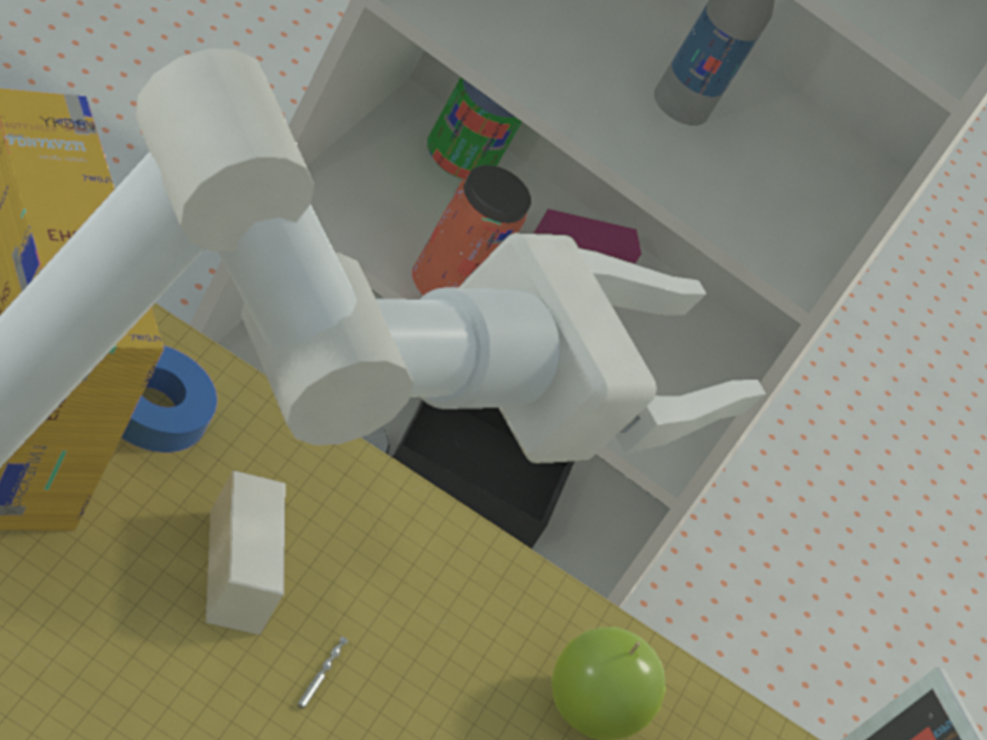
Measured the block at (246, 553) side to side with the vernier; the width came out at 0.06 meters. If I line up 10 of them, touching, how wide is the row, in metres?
0.6 meters

